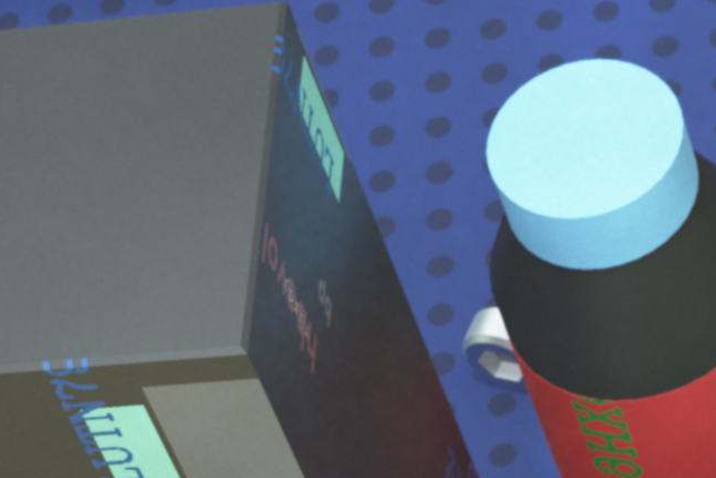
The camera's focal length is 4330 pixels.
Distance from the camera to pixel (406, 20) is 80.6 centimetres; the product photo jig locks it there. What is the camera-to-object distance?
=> 80.6 centimetres
